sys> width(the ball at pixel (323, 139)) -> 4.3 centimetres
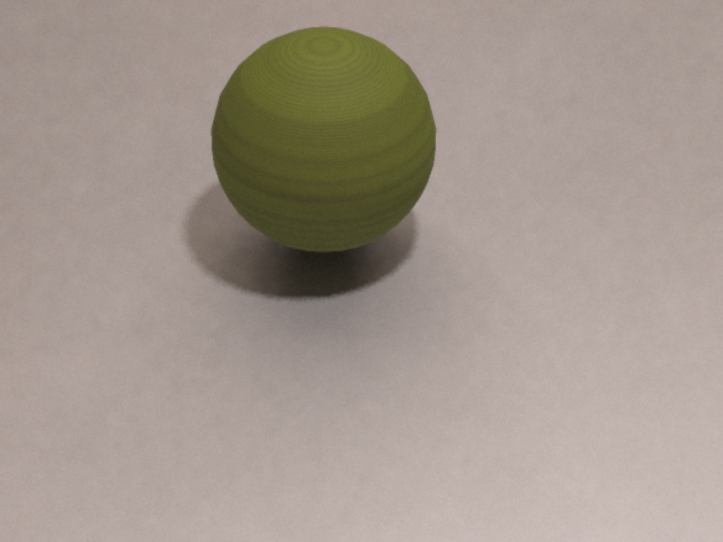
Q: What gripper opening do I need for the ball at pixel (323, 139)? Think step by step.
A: Real span ≈ 4.3 cm (from the question)
So the width is 4.3 cm.
